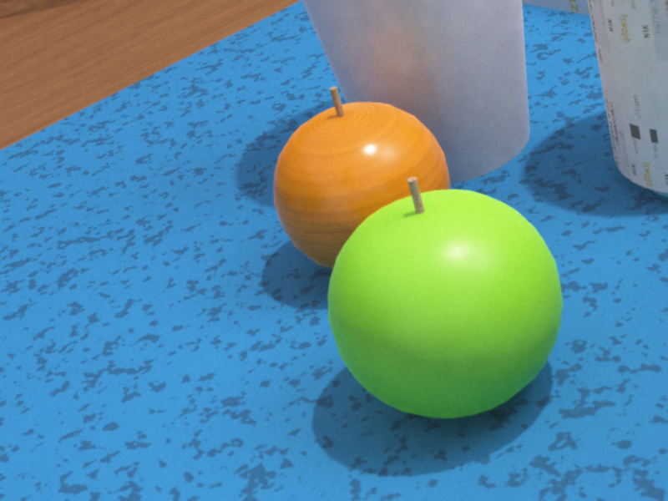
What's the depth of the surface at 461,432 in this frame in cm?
36.3
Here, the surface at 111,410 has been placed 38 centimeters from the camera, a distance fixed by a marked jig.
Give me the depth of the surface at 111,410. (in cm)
38
